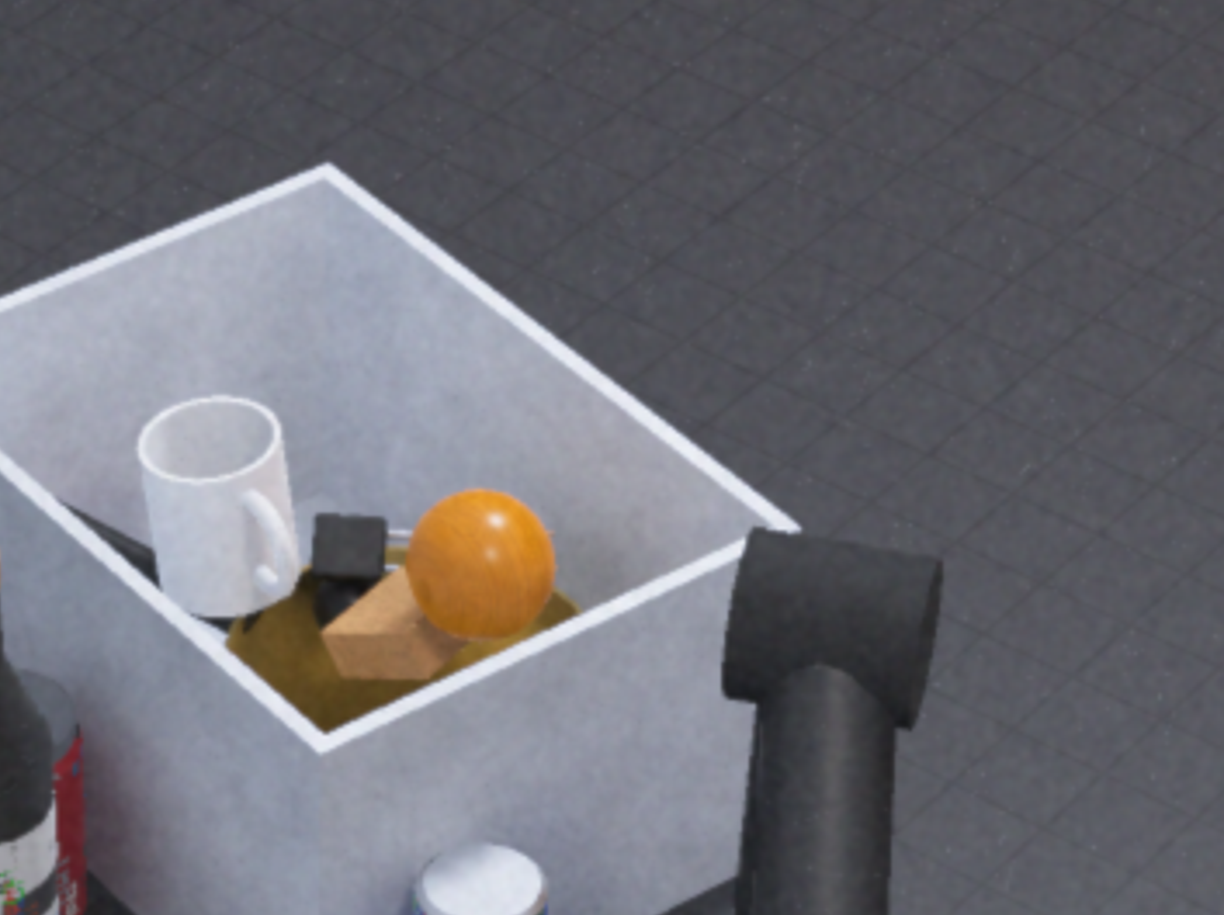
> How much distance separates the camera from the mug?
Estimated at 290 centimetres.
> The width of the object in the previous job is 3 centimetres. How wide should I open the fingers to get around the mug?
It measures about 7 centimetres.
